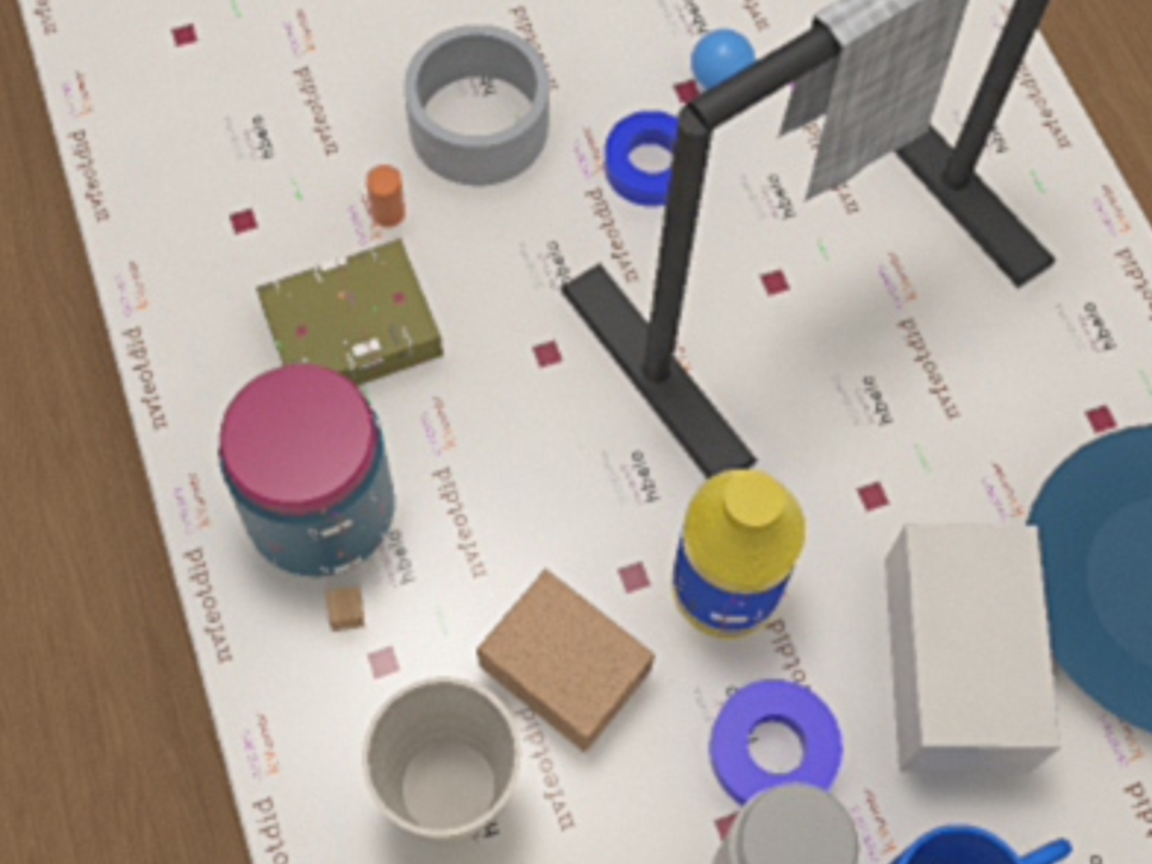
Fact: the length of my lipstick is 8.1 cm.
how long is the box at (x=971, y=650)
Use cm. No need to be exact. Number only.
13
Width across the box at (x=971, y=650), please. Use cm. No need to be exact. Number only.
8
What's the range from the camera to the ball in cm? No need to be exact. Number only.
110
